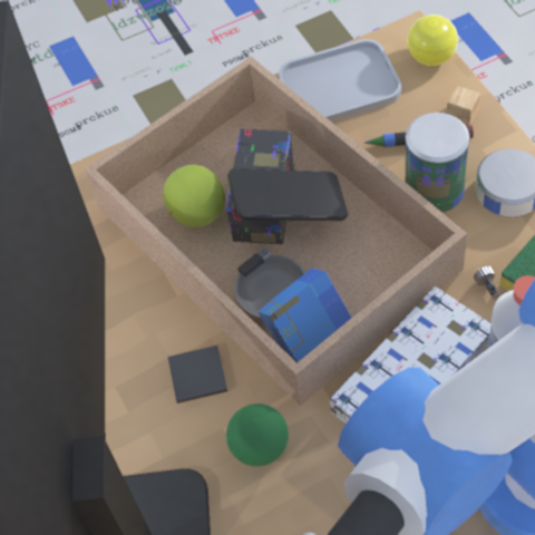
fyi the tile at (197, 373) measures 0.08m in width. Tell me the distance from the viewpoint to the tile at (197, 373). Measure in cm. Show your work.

True size = 8.0 cm (given)
Opposite edges: (172, 380), (222, 368)
Apparent size = √((222 − 172)² + (380 − 368)²) = 51 px
Focal length ≈ 1160 px
Depth = focal length × true size ÷ apparent size = 1160 × 8.0 ÷ 51 = 182.0 cm
